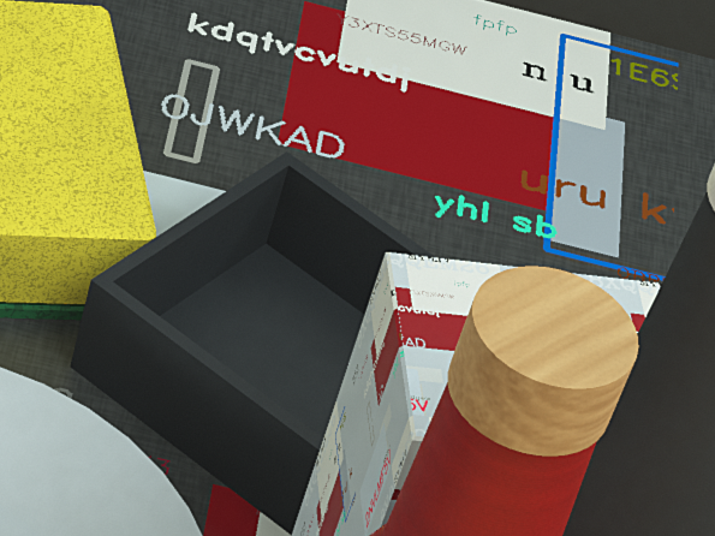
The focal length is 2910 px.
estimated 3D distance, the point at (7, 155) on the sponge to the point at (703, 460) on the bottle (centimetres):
36.5
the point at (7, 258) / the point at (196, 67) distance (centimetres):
15.6
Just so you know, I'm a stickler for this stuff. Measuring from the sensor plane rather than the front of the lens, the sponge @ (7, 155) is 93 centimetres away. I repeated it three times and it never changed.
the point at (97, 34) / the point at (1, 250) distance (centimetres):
10.8
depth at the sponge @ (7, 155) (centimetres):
93
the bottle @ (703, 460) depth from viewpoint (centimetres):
61.2
